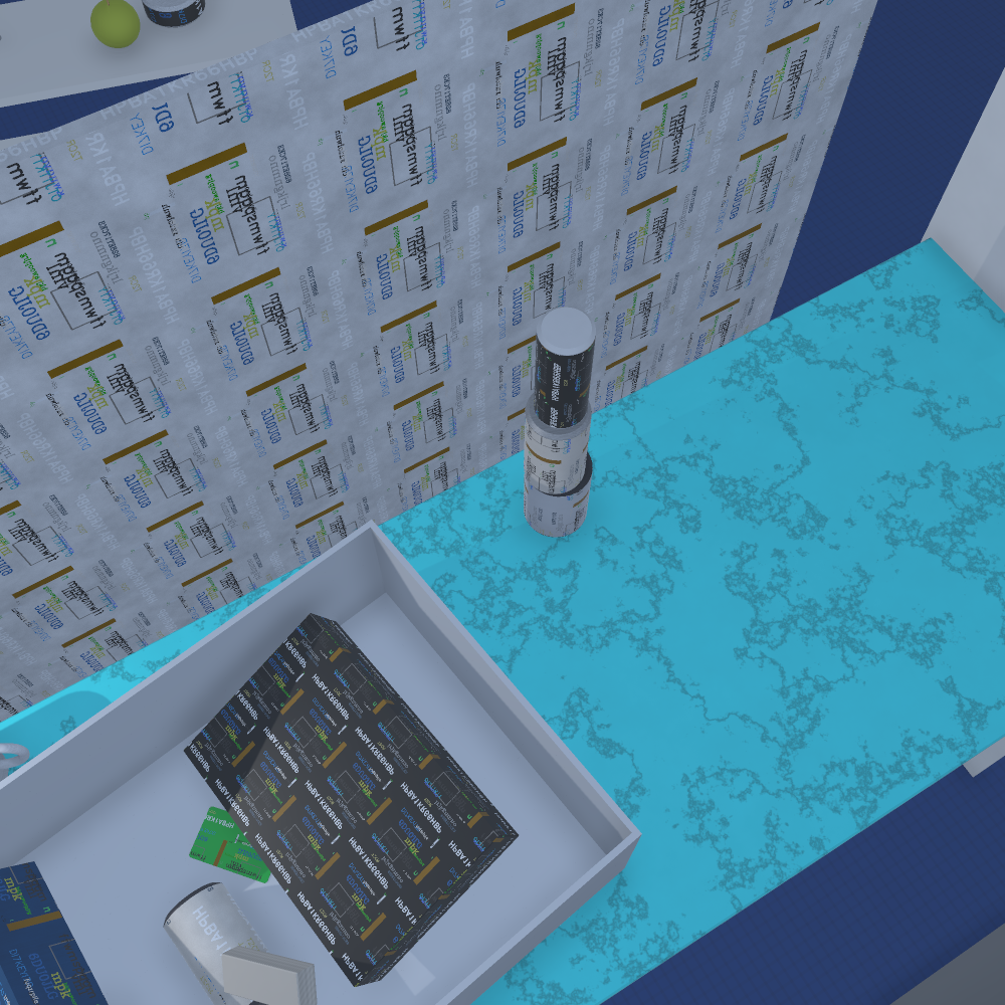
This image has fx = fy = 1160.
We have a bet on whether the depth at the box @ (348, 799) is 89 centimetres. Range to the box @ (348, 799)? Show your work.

Physical size ≈ 29.9 cm
Edge pixels: (244, 685), (441, 916)
Size in pixels = √((441 - 244)² + (916 - 685)²) = 304 px
Distance = focal length · physical size / size in pixels = 1160 · 29.9 / 304 = 114.1 cm
